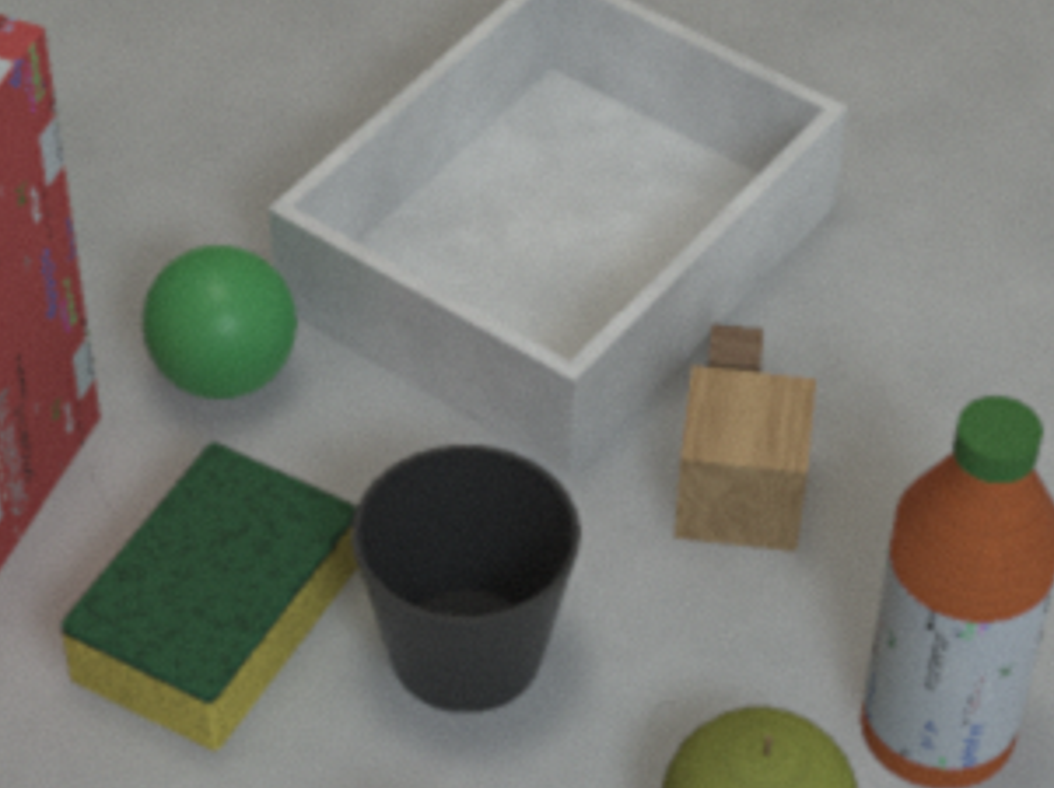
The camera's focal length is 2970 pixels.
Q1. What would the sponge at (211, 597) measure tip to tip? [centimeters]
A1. 11.5

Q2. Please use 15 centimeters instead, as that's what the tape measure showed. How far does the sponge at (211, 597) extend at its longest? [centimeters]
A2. 15

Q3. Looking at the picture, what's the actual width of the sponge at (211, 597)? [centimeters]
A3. 10.5

